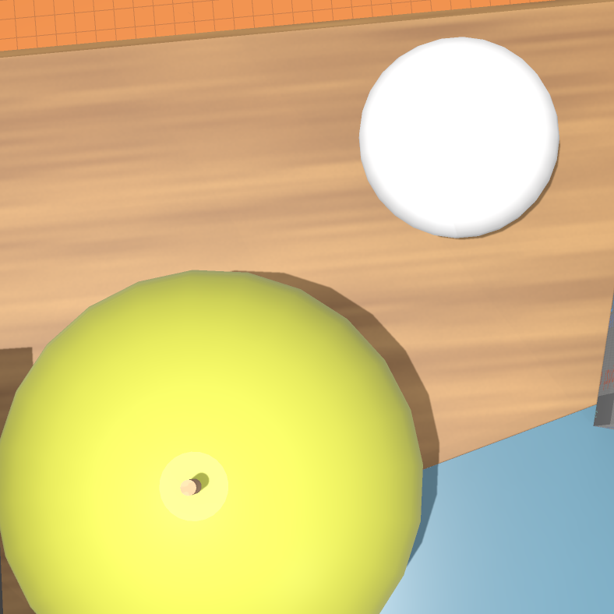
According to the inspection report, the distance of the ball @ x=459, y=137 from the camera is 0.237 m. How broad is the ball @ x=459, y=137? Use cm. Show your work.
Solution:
Depth = 23.7 cm (your figure)
Edge pixels: (387, 207), (529, 66)
Size in pixels = sqrt((529 - 387)^2 + (207 - 66)^2) = 200 px
Focal length: about 1590 px
Physical size = depth * size in pixels / focal length = 23.7 * 200 / 1590 = 3.0 cm
